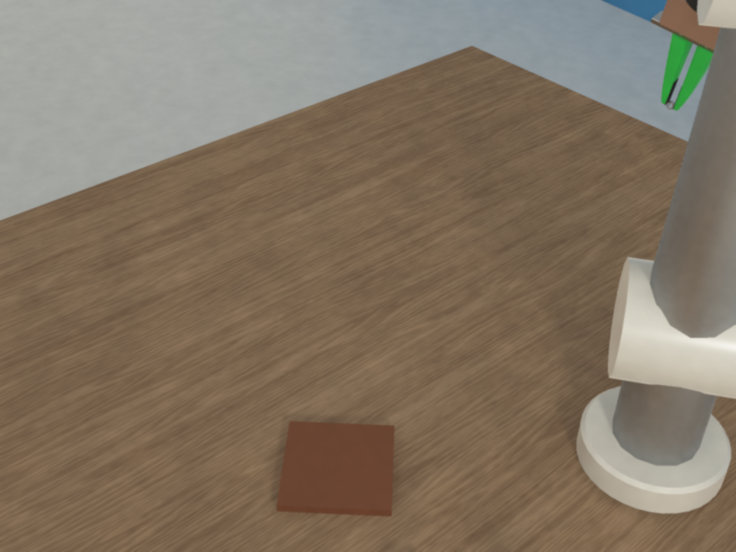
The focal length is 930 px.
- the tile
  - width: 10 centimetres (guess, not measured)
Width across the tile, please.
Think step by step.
Depth ≈ 87.8 cm
Edges: (283, 466), (392, 471)
Apparent span = sqrt((392 - 283)^2 + (471 - 466)^2) = 109 px
Real span = depth * apparent span / focal length = 87.8 * 109 / 930 = 10.3 cm
